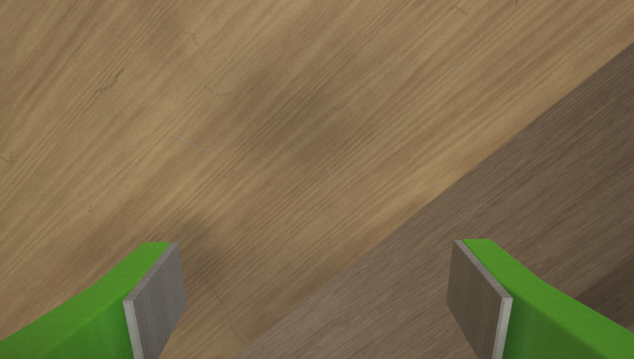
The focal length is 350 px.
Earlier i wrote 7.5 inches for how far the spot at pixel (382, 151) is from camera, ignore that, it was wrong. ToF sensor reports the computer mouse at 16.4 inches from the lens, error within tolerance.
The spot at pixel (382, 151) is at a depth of 5.8 inches.
